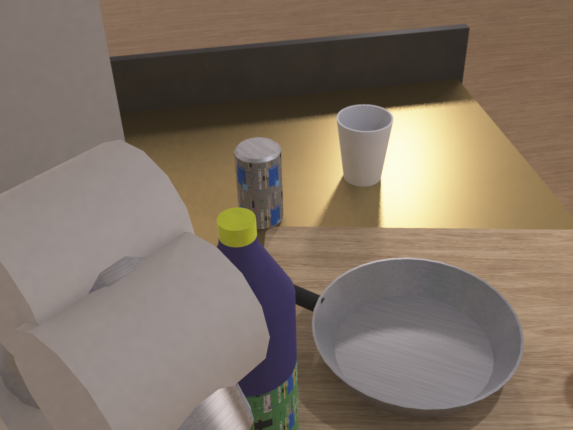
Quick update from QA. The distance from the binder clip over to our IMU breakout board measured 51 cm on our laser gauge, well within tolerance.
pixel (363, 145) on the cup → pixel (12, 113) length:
60.8 cm
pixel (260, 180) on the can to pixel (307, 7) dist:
331.3 cm
